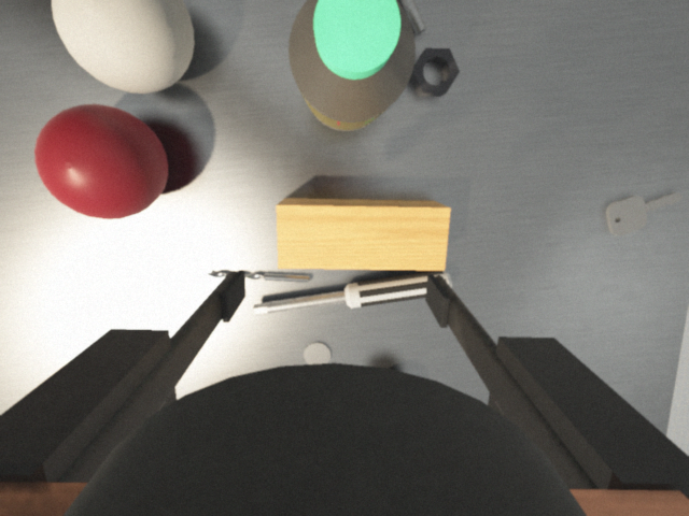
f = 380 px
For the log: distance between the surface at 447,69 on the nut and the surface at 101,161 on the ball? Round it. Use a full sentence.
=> A string stretched from the surface at 447,69 on the nut to the surface at 101,161 on the ball would measure 0.21 m.
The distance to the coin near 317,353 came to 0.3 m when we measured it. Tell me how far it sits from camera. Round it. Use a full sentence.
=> Relative to the camera, the coin near 317,353 sits at a depth of 0.3 m.
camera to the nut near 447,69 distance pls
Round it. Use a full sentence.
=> Relative to the camera, the nut near 447,69 sits at a depth of 0.24 m.
